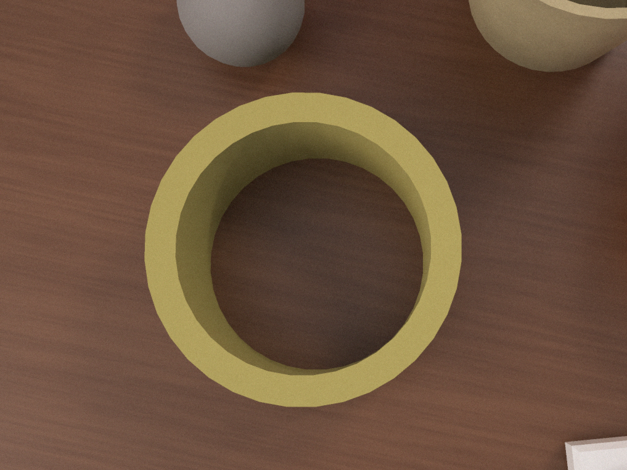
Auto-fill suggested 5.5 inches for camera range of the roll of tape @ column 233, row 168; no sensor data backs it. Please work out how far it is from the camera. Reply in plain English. Looks like 10.2 inches.
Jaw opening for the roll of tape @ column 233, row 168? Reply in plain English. Roughly 3.7 inches.
